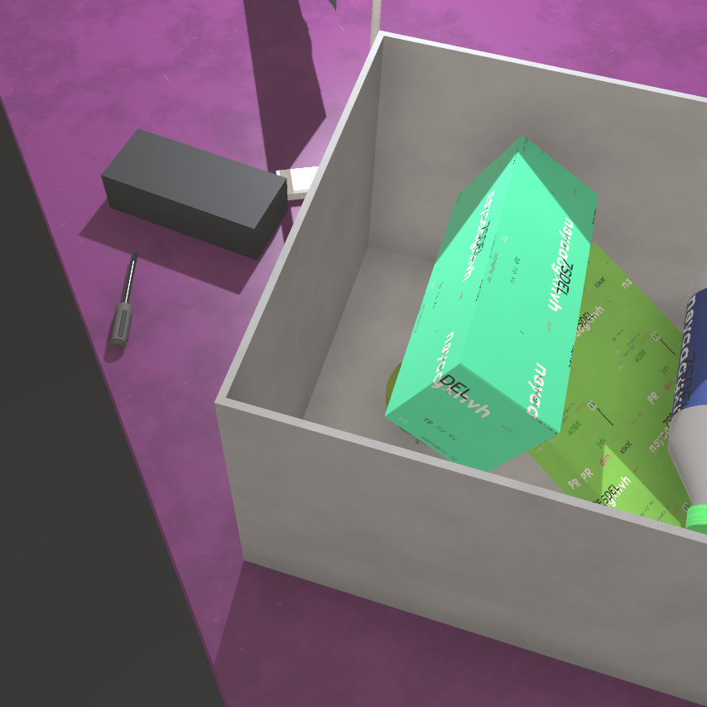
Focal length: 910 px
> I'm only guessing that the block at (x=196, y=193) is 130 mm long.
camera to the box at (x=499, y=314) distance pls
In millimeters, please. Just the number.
504
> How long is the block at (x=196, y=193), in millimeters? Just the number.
155
